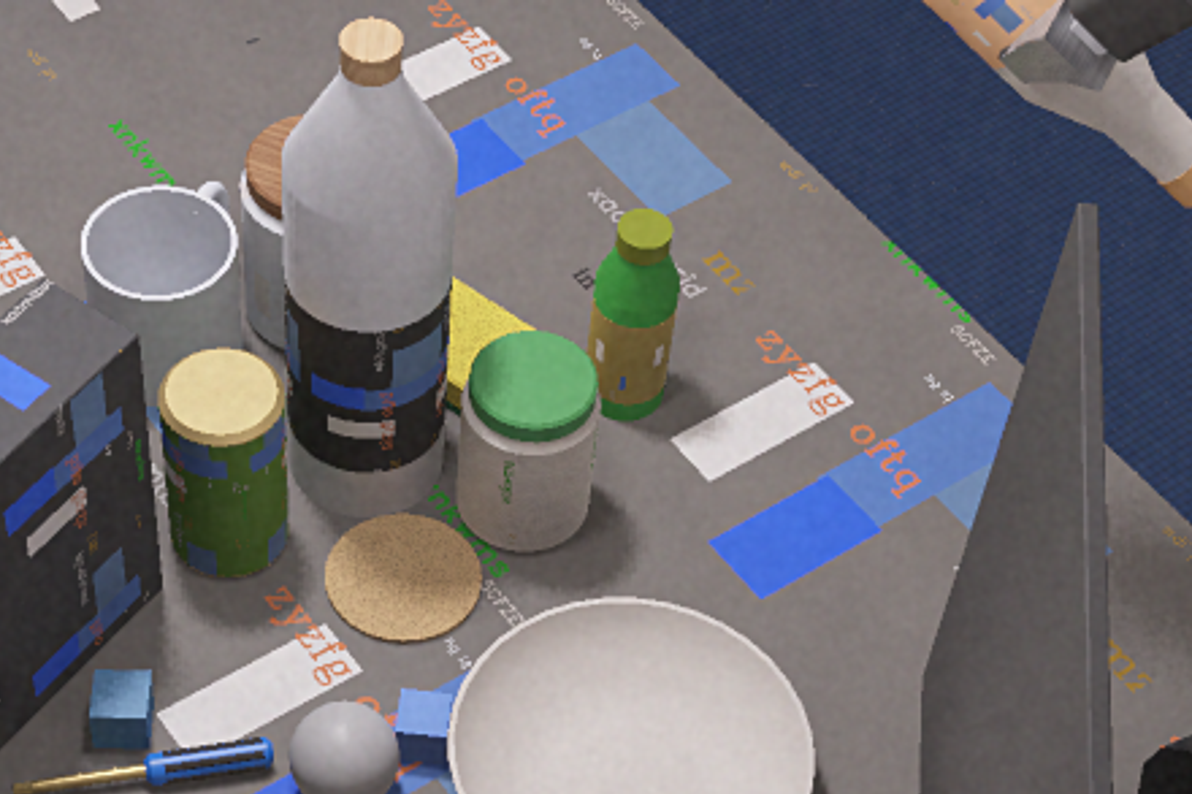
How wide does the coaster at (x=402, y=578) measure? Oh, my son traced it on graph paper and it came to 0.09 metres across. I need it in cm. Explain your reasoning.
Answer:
Actual size ~ 9.0 cm (from the question)
Answer: 9.0 cm
